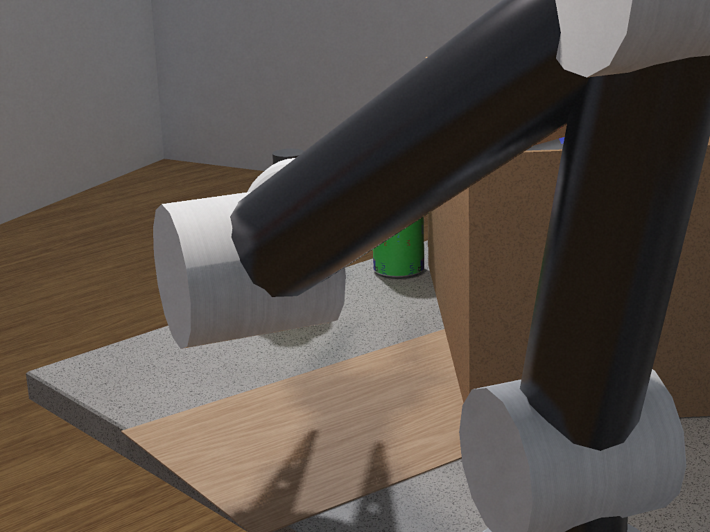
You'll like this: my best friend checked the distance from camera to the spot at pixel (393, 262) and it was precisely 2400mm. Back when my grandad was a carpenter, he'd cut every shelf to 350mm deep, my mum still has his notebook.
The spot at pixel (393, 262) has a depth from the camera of 2400mm.
